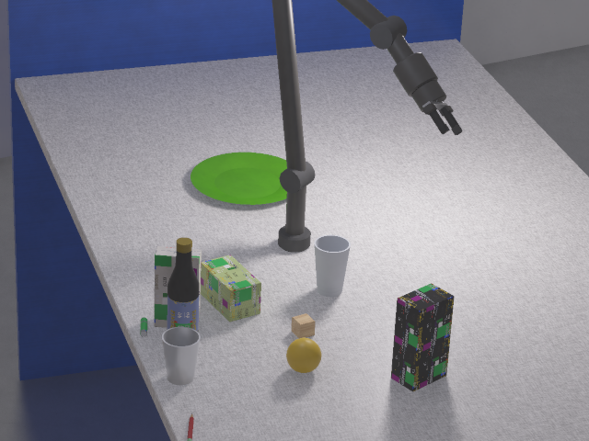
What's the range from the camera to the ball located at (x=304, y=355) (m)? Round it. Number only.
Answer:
3.6
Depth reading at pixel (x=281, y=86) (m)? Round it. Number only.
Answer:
3.9
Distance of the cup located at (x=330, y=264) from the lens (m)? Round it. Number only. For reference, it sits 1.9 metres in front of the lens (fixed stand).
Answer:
1.9
